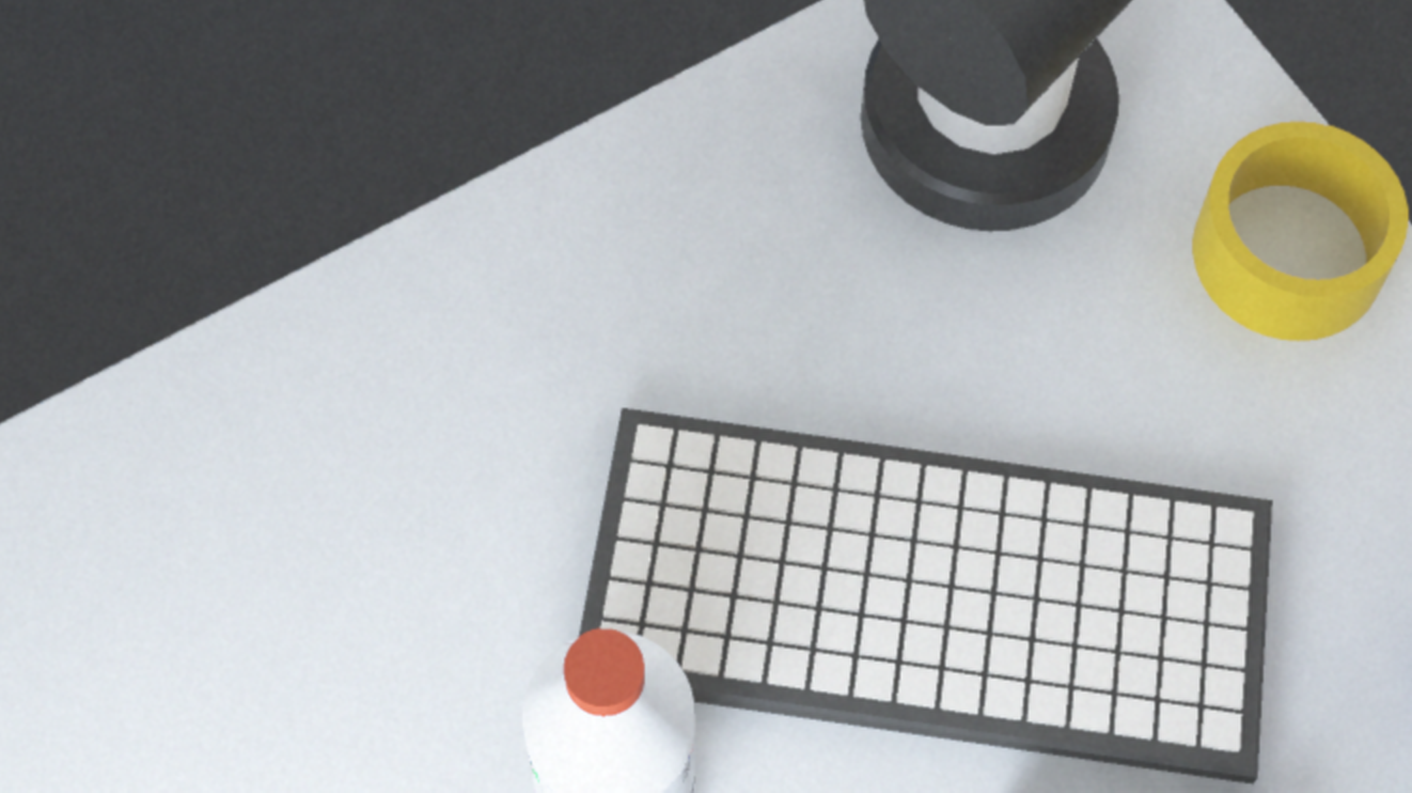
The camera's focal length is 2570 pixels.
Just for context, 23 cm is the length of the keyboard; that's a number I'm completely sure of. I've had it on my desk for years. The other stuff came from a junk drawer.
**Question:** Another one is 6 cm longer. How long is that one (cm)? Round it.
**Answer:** 29 cm.

